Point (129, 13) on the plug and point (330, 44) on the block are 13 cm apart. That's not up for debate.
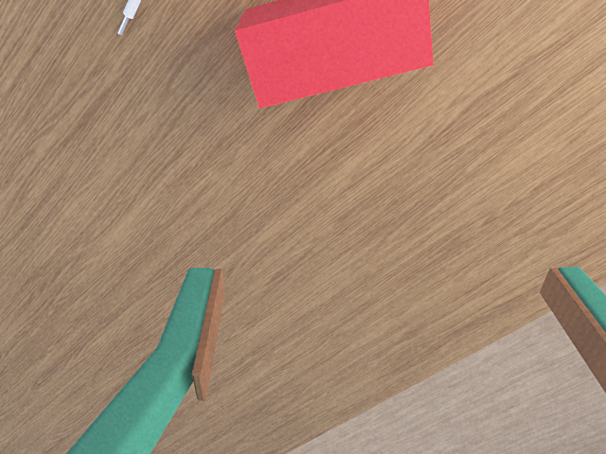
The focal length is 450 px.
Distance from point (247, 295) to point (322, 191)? 13 cm
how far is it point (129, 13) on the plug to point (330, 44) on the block 13 cm
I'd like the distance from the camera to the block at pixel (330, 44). 23 cm
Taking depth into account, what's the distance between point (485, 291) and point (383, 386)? 16 cm
